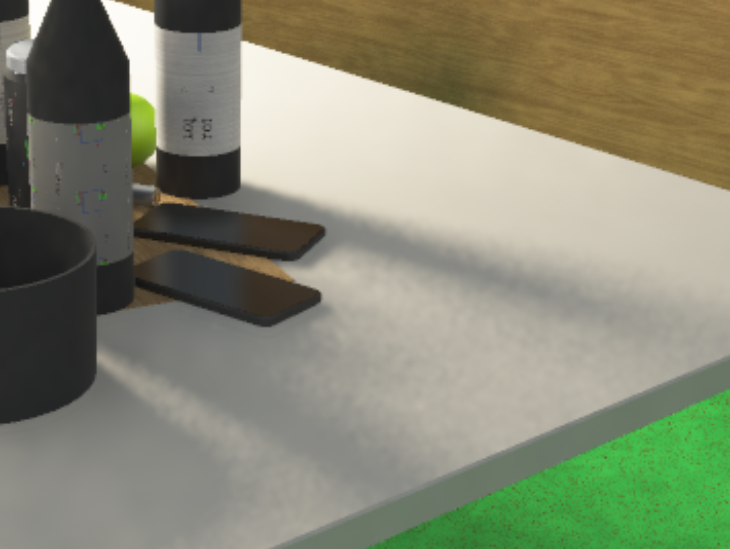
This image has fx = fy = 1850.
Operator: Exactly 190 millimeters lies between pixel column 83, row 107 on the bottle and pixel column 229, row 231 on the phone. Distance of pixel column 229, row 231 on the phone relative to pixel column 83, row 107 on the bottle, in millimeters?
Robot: 190 millimeters
